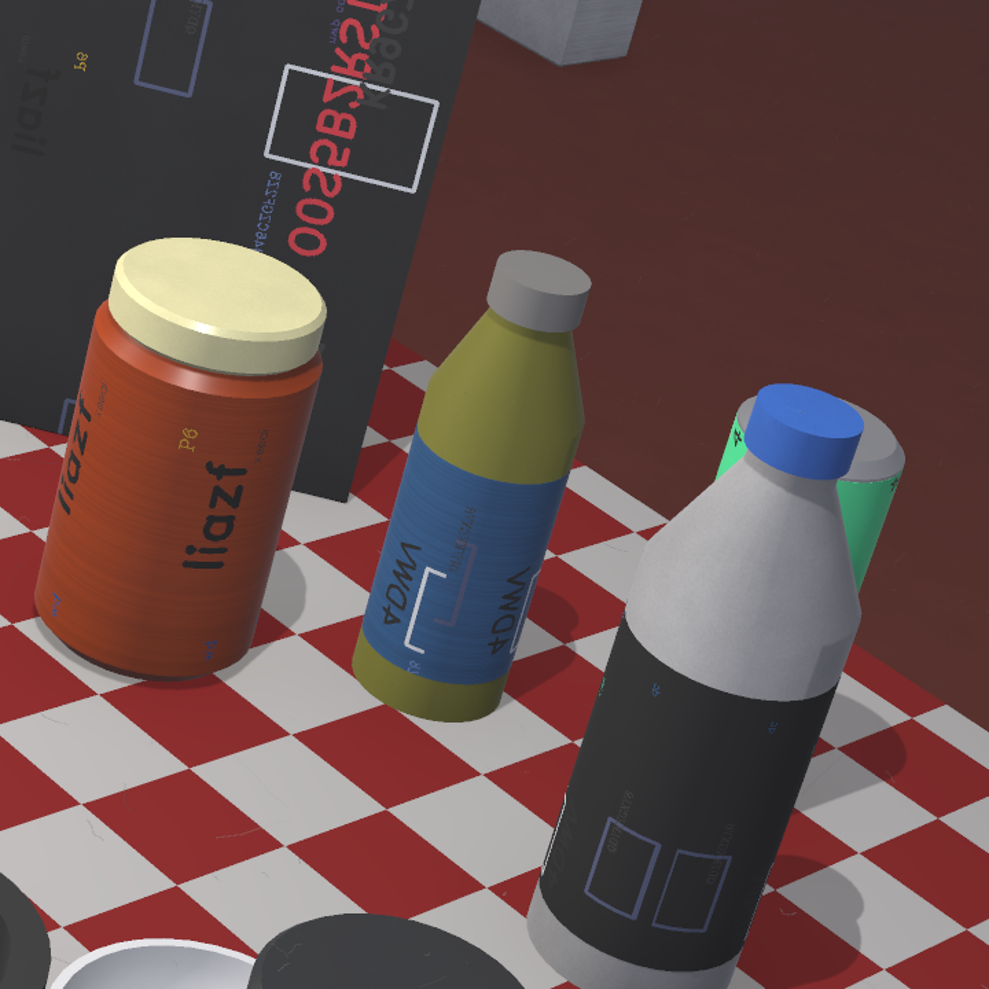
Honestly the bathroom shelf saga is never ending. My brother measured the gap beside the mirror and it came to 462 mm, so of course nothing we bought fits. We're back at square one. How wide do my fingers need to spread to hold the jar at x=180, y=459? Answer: Somewhere near 71 mm.
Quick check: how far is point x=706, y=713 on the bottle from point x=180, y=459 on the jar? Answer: I get 191 mm.
